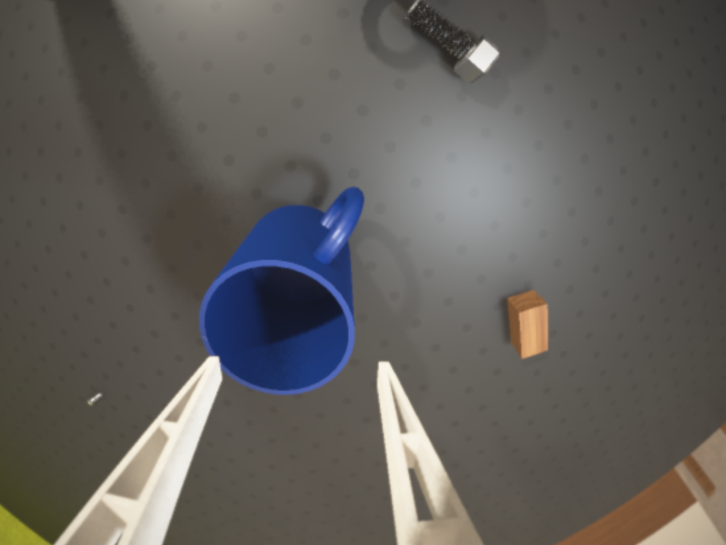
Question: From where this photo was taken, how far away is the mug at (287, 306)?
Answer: Around 0.297 metres.

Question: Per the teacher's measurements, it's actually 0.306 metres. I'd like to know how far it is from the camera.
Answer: 0.306 metres.

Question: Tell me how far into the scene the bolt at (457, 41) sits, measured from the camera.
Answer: Around 0.227 metres.

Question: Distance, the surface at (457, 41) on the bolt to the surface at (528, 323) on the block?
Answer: Around 0.229 metres.

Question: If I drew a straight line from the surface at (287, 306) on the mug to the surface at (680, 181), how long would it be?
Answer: Around 0.399 metres.

